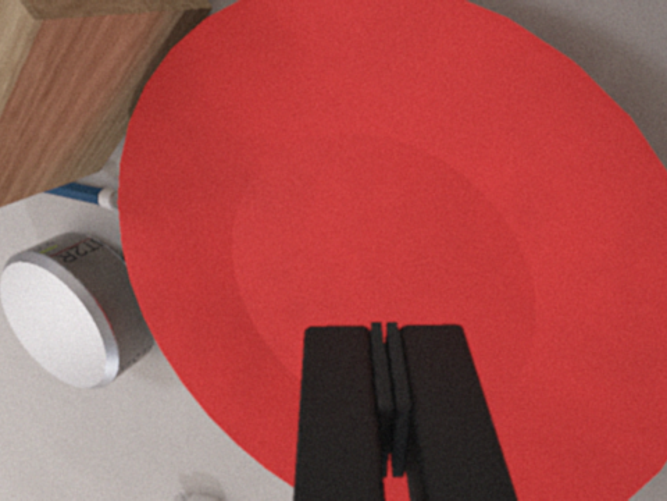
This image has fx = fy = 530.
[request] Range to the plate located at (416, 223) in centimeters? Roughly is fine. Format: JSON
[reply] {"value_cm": 20}
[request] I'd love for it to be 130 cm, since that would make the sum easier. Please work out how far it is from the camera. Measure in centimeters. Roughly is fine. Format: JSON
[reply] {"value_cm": 20}
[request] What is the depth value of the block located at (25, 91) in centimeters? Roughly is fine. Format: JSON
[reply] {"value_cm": 17}
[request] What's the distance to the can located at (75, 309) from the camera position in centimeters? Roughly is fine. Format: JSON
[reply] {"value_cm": 27}
